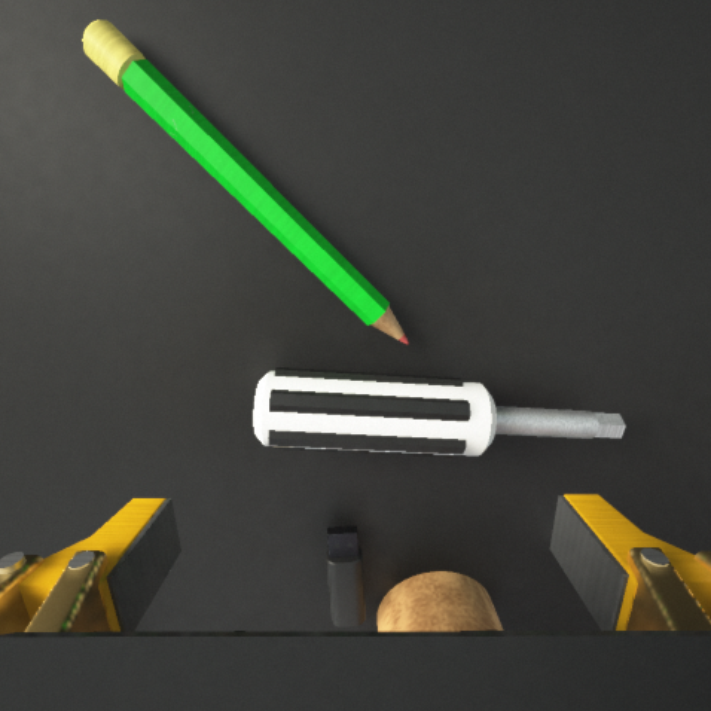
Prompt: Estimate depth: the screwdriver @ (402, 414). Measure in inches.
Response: Around 4.5 inches.

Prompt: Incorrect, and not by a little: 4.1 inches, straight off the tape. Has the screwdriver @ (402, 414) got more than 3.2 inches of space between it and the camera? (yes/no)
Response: Yes.

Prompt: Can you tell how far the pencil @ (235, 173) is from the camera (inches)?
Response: Around 3.8 inches.

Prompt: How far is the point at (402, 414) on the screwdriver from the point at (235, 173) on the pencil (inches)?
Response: Around 2.9 inches.

